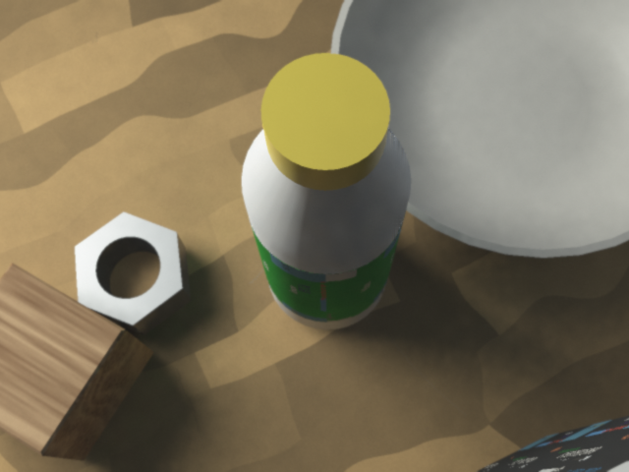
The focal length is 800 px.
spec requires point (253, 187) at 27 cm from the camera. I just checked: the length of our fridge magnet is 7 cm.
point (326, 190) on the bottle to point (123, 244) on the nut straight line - 14 cm
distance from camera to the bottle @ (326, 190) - 19 cm
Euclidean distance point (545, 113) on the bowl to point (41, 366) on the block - 22 cm
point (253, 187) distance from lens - 22 cm
